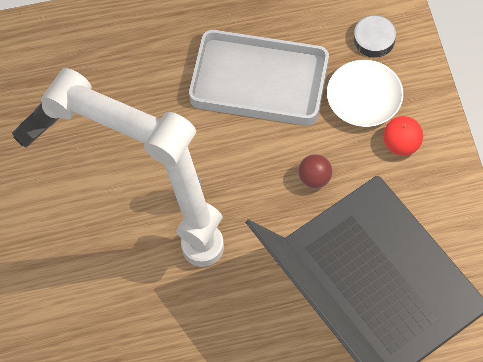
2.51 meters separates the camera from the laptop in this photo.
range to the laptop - 2.51 meters.
